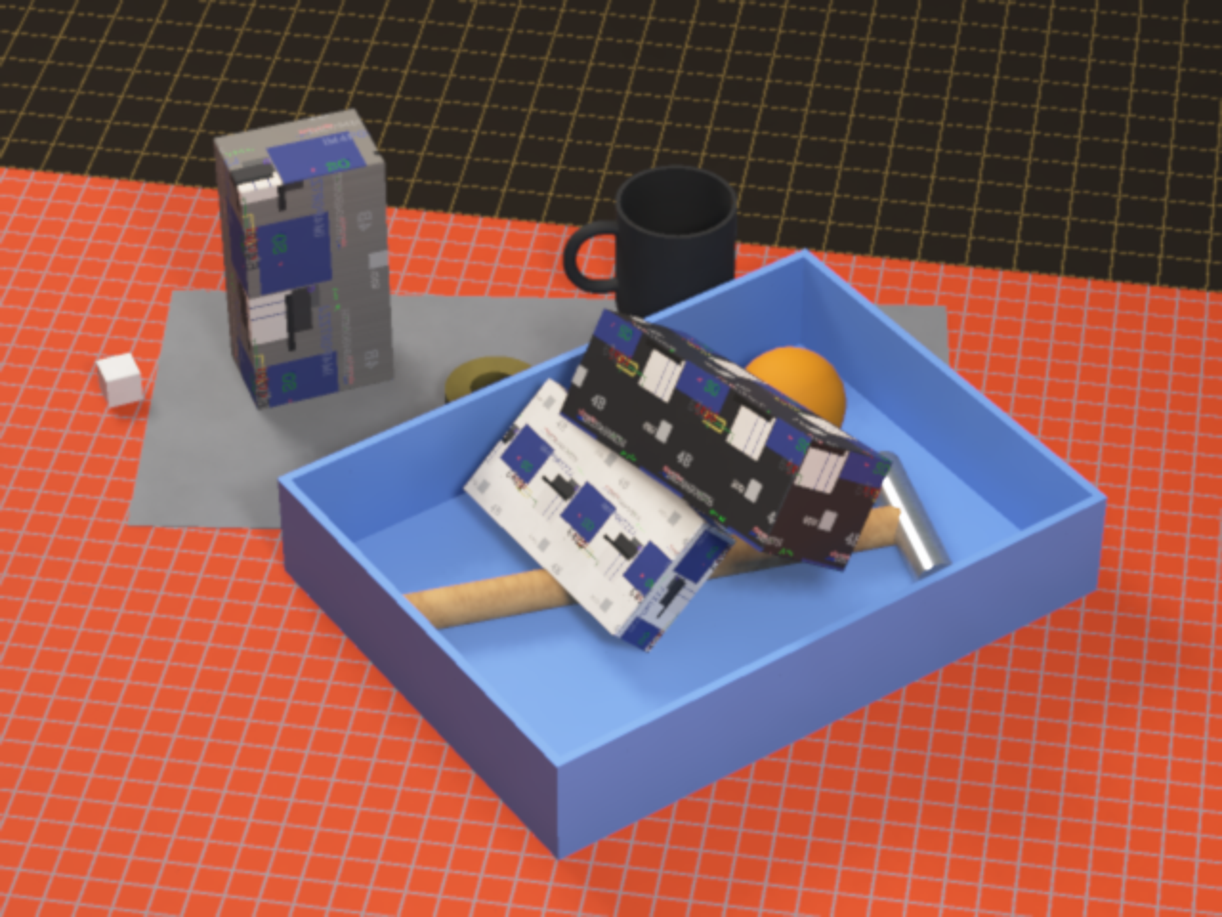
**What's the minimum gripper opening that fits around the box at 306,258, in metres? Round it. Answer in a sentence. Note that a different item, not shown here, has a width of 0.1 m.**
In reality, the box at 306,258 is 0.1 m wide.

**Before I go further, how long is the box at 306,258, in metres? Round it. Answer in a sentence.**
The true length of the box at 306,258, not its pixel size, is 0.2 m.

